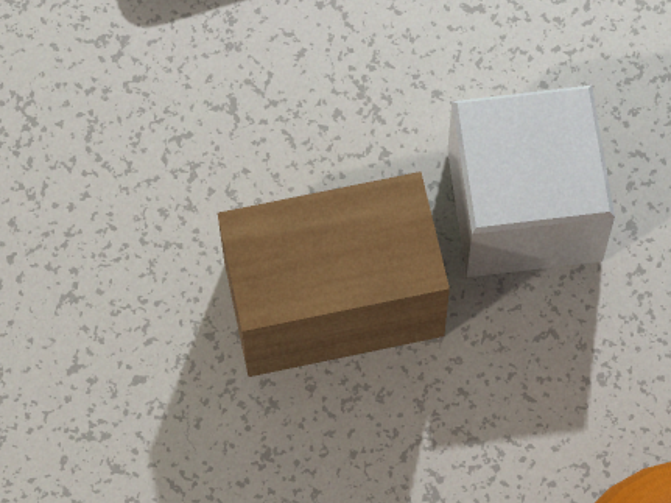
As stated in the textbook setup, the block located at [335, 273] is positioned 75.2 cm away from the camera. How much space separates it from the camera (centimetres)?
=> 75.2 cm
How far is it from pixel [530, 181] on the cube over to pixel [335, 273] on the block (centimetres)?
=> 6.5 cm
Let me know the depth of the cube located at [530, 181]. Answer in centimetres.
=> 76.5 cm
